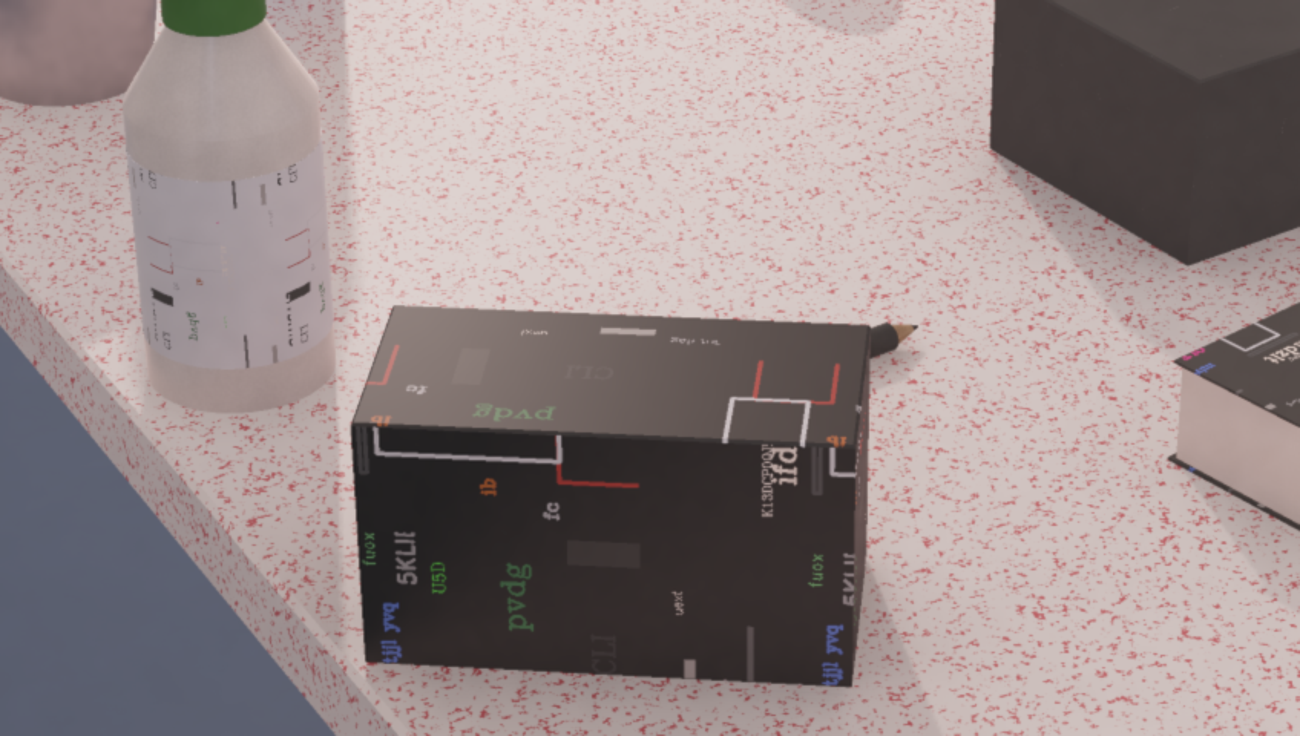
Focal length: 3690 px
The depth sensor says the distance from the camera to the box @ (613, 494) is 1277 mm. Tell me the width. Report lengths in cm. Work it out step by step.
Distance from the camera = 127.7 cm (given)
Endpoints: (355, 485), (867, 506)
Span in the image = √((867 - 355)² + (506 - 485)²) = 512 px
Actual span = distance from the camera × span in the image / focal length = 127.7 × 512 / 3690 = 17.7 cm
